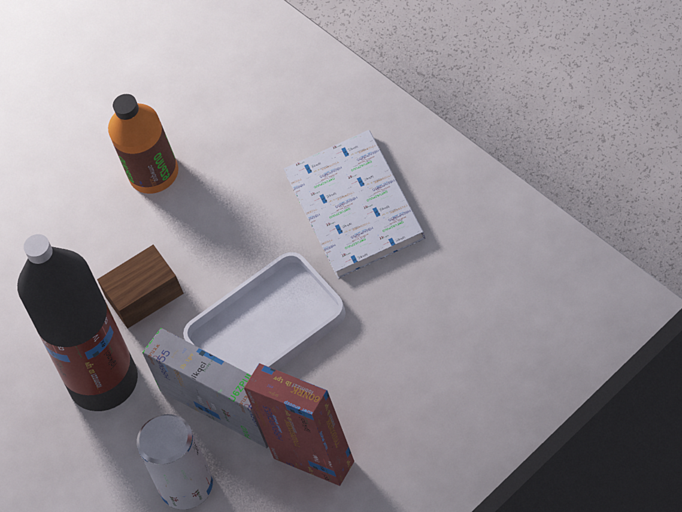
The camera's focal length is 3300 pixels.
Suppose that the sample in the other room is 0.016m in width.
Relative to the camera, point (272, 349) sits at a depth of 4m.
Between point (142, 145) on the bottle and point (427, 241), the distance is 0.37m.
